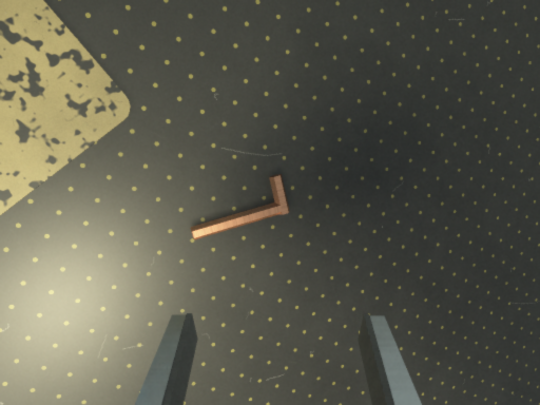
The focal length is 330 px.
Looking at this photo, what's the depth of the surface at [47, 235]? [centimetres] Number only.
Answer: 20.3
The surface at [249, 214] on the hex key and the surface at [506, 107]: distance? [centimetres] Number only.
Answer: 24.4
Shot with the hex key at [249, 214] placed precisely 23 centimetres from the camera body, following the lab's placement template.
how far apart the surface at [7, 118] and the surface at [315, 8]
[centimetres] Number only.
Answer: 20.3
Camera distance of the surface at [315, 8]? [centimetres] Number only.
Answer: 23
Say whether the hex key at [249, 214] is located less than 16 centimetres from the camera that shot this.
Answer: No
